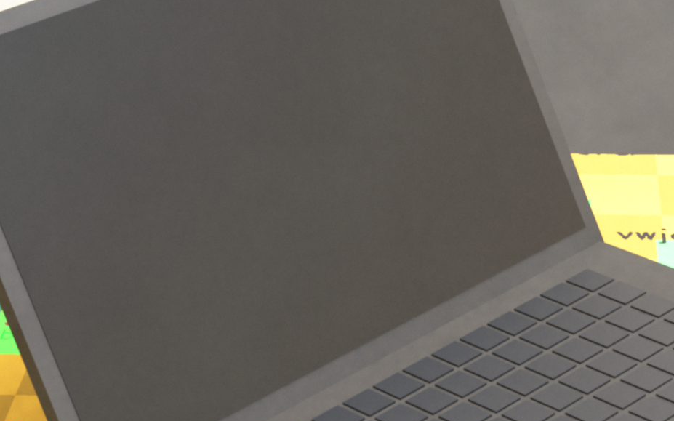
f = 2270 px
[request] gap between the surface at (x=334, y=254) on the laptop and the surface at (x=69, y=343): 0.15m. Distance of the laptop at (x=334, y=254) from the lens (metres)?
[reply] 1.03
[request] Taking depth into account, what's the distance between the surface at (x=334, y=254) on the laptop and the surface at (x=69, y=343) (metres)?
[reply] 0.15
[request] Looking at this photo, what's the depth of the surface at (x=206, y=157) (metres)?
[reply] 0.994
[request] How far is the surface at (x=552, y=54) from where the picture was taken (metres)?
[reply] 2.487
